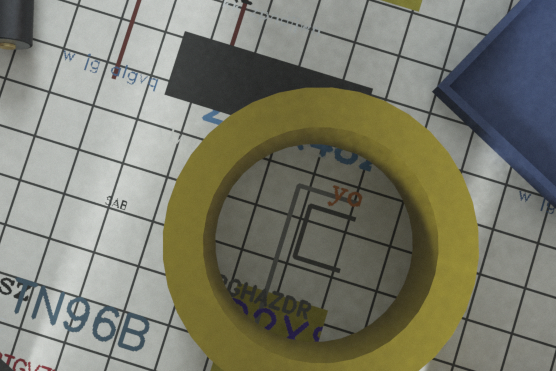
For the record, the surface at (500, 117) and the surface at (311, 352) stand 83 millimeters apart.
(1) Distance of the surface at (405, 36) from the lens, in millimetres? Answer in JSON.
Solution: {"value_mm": 214}
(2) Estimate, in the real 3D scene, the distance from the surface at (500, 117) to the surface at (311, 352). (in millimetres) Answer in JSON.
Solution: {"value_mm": 83}
